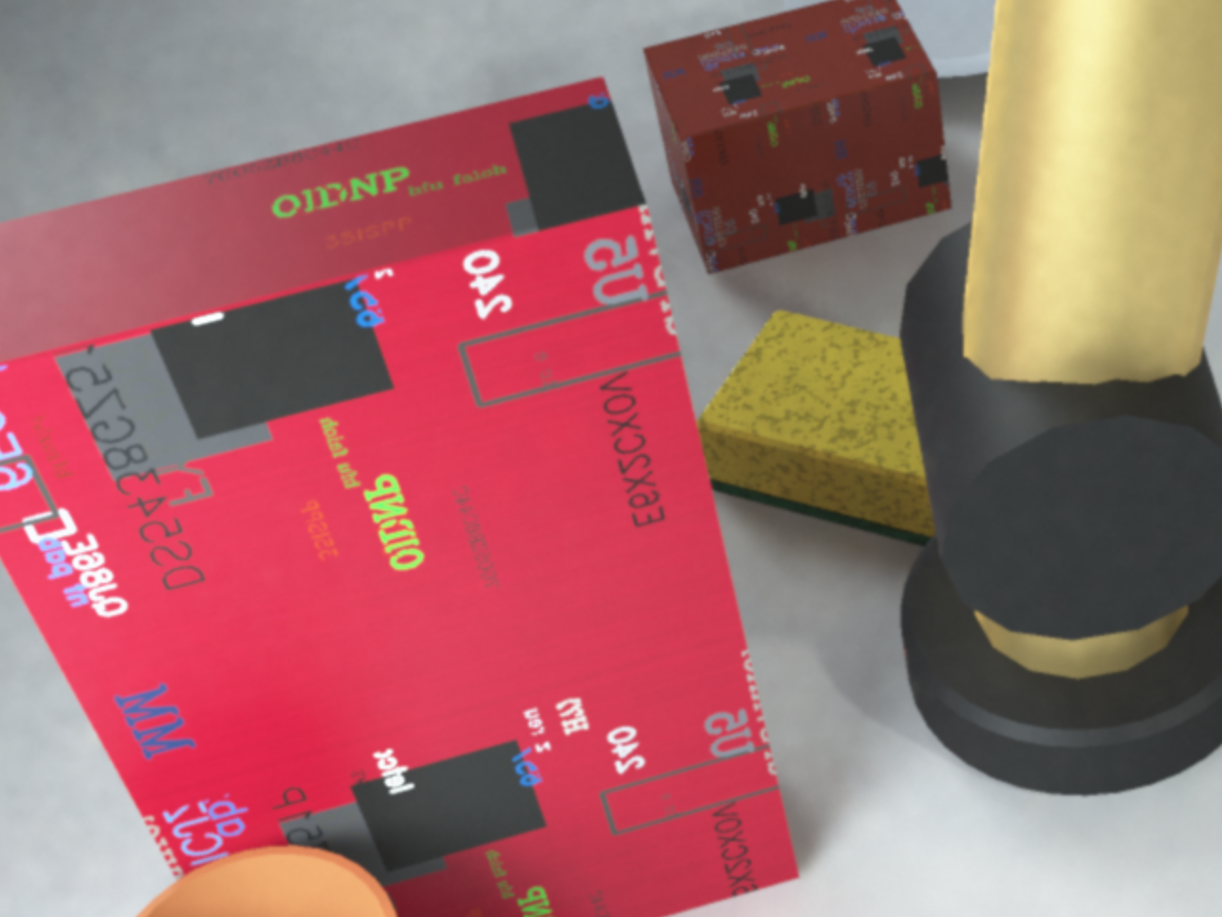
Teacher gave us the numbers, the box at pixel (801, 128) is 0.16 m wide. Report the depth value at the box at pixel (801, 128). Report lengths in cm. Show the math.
Real span ≈ 16.0 cm (from the question)
Opposite edges: (669, 162), (939, 93)
Span in the image = sqrt((939 - 669)^2 + (162 - 93)^2) = 279 px
Focal length ≈ 2410 px
Distance from the camera = focal length * real span / span in the image = 2410 * 16.0 / 279 = 138.2 cm
